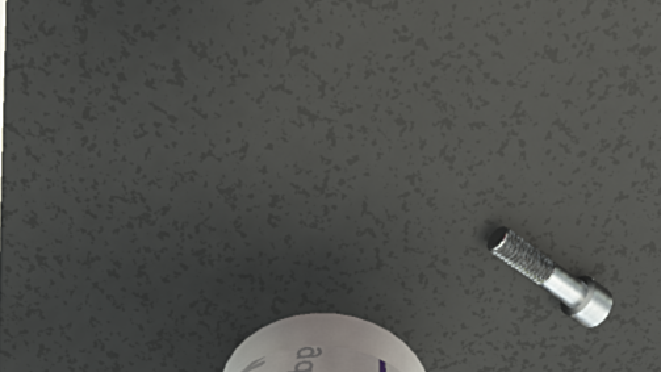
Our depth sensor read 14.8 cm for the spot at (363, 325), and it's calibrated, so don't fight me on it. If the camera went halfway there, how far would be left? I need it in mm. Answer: 74mm
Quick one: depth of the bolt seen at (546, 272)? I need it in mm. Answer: 134mm
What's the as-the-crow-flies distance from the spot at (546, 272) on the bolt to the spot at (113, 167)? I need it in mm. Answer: 95mm
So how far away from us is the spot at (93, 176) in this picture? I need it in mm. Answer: 138mm
